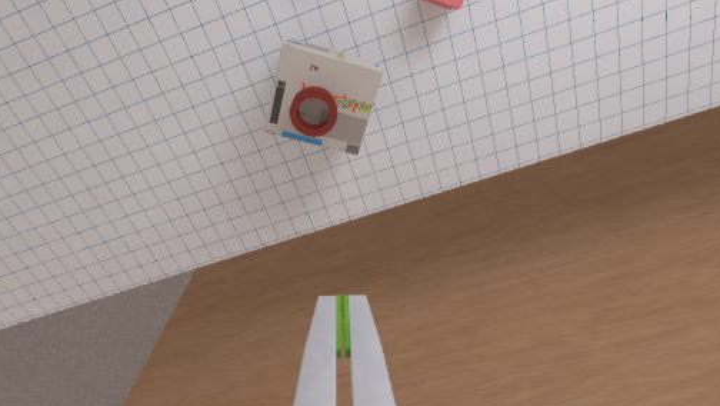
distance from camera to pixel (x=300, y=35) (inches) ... 17.3
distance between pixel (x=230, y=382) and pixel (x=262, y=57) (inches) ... 26.1
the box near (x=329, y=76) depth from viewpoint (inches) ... 14.8
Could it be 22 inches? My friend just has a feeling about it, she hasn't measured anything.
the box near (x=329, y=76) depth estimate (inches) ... 14.8
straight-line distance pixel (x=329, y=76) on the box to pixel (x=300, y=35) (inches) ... 4.1
